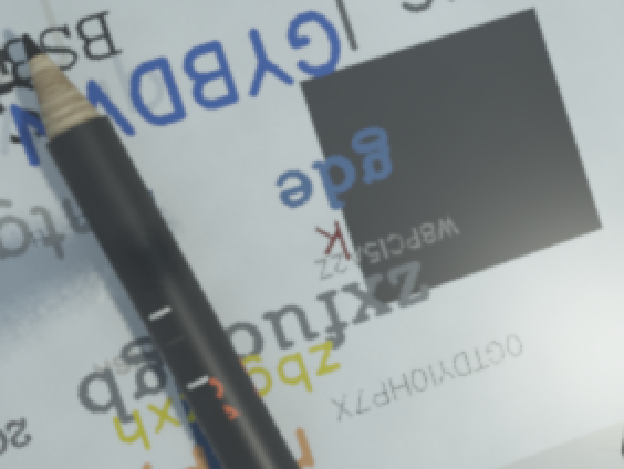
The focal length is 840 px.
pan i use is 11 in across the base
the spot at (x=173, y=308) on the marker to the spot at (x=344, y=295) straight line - 2 in
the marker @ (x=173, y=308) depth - 8 in
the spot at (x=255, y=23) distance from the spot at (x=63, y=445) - 5 in
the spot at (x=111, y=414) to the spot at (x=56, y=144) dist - 3 in
